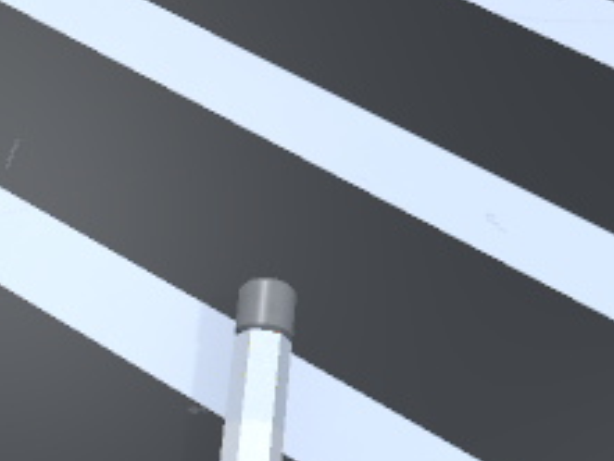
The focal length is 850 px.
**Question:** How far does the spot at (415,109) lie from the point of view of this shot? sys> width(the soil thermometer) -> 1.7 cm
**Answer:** 19.5 cm

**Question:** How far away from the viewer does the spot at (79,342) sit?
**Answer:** 15.6 cm

